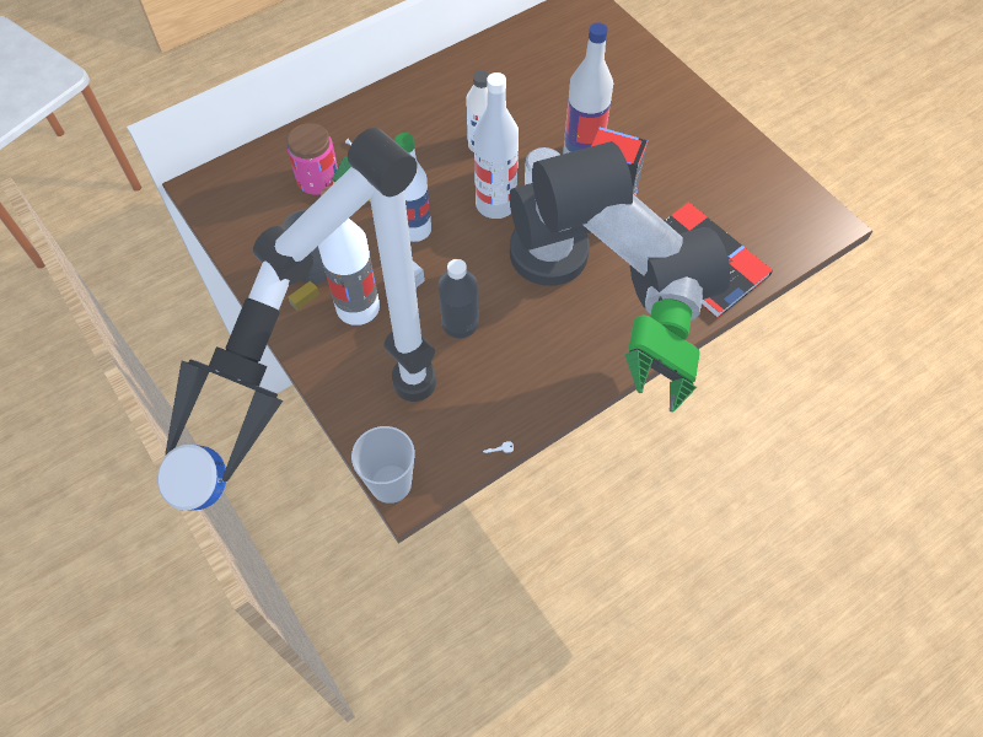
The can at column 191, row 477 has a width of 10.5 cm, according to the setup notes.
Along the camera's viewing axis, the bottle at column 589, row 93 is 185.5 cm out.
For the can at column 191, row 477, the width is 10.5 cm.
